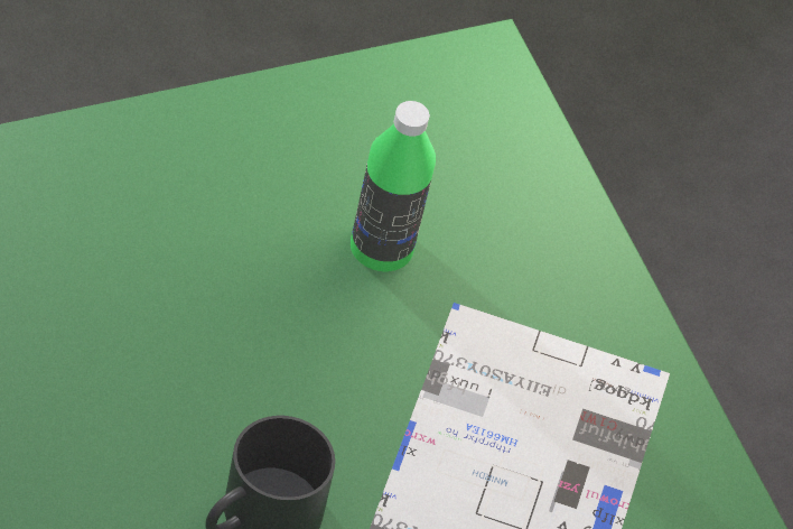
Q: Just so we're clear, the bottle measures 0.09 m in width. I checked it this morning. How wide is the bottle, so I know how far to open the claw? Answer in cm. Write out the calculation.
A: Real size ≈ 9.0 cm (your figure)
So the width is 9.0 cm.
